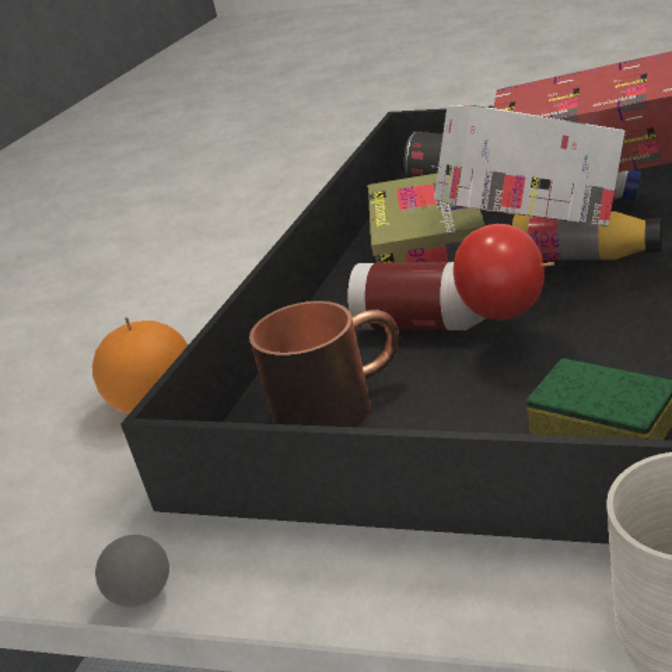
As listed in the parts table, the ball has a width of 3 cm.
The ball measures 3 cm across.
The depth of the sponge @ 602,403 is 46 cm.
